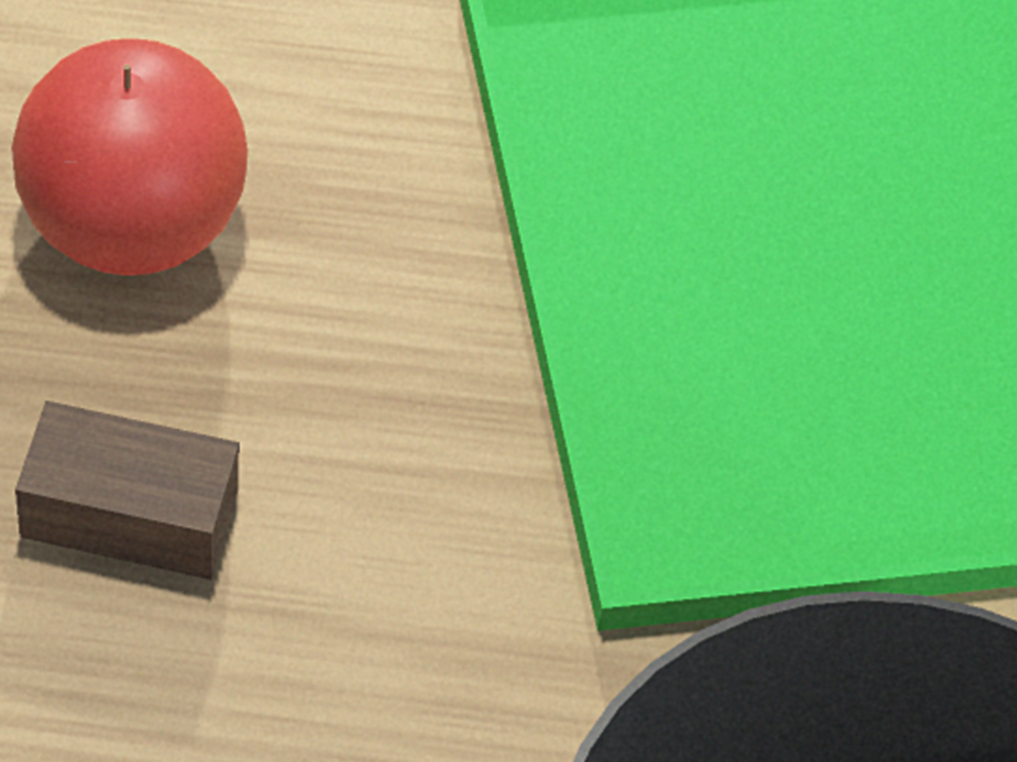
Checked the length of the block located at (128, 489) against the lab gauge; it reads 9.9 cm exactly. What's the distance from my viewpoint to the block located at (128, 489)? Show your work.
Real span ~ 9.9 cm (as stated)
Endpoints: (22, 466), (231, 512)
Span in pixels = sqrt((231 - 22)**2 + (512 - 466)**2) = 214 px
Focal length ~ 3000 px
Distance = focal length * real span / span in pixels = 3000 * 9.9 / 214 = 138.8 cm
